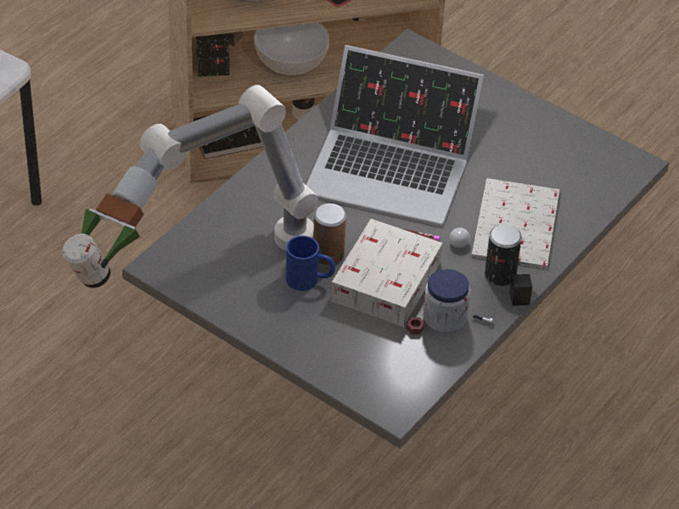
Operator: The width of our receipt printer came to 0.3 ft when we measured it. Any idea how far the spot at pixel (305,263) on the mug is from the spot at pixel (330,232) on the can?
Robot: 0.3 ft
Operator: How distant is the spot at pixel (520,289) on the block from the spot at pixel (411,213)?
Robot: 1.1 ft
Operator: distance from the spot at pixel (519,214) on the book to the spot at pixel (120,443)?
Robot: 3.7 ft
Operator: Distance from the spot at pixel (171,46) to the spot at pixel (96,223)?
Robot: 5.2 ft
